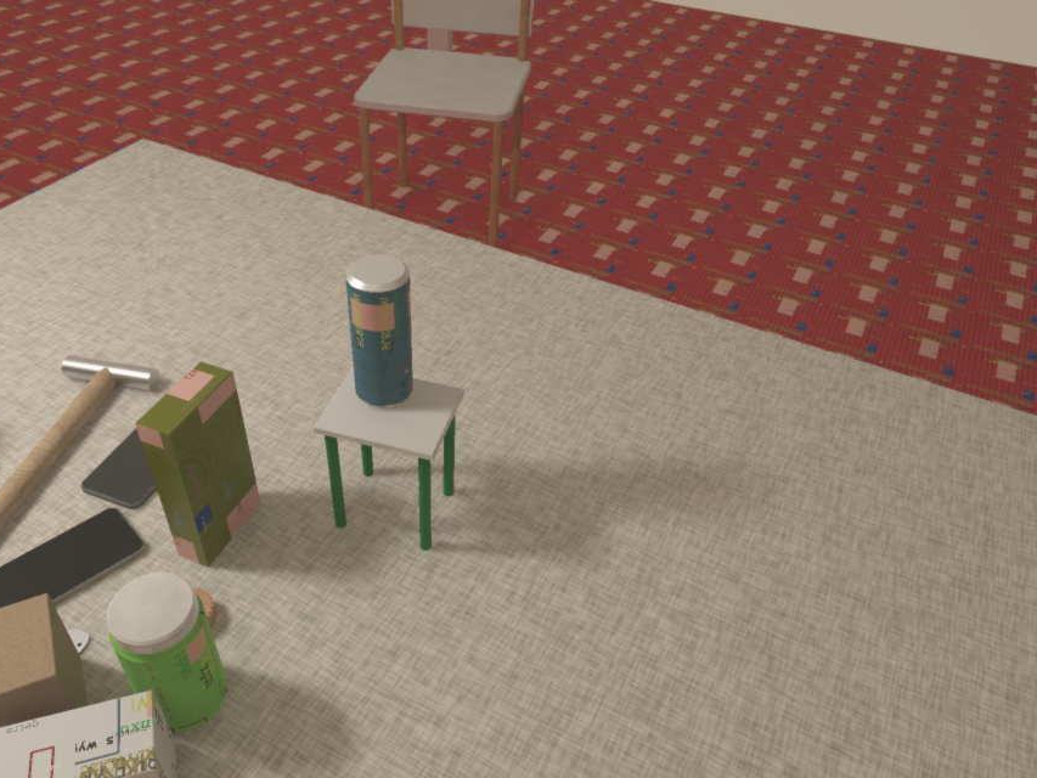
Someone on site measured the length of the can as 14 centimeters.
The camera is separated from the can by 71 centimeters.
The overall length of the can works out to 14 centimeters.
